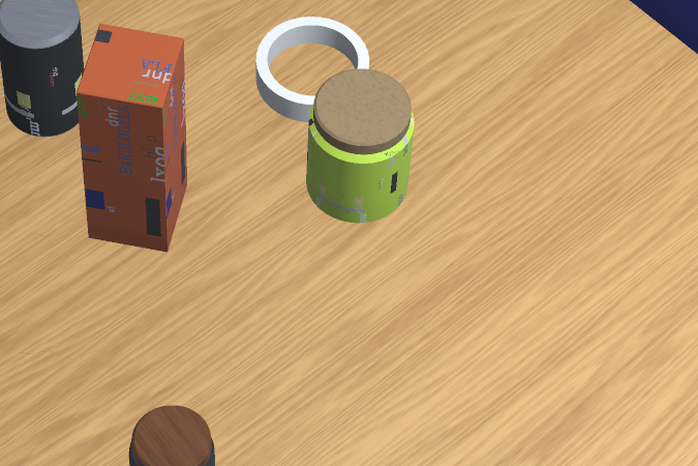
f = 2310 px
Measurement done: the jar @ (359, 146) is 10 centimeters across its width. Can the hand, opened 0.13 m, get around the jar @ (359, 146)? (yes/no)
yes
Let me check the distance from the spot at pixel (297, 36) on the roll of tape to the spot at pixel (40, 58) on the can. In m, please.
approx. 0.31 m
